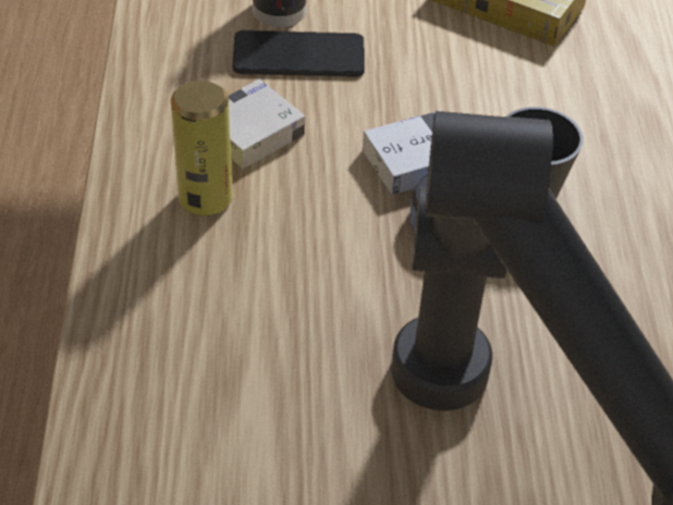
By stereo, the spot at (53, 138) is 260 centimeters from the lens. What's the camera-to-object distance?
260 centimeters
